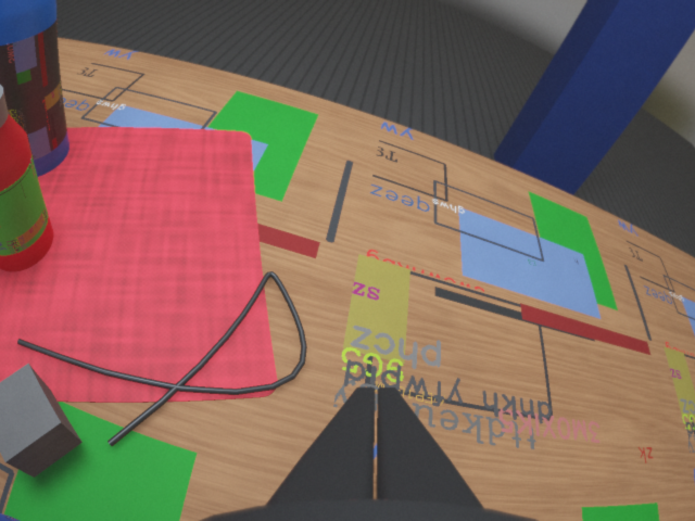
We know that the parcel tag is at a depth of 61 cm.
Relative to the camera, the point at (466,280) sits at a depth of 28 cm.
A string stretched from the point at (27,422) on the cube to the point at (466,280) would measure 27 cm.
